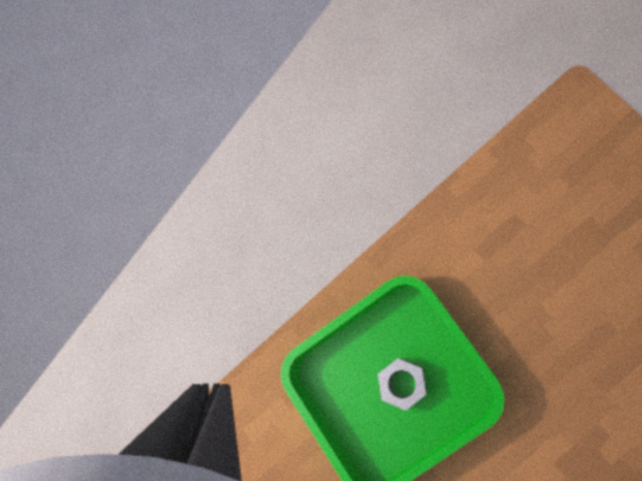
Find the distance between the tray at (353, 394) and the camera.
14.9 in
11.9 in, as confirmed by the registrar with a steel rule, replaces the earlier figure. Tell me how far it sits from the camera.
11.9 in
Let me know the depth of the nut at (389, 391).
11.3 in
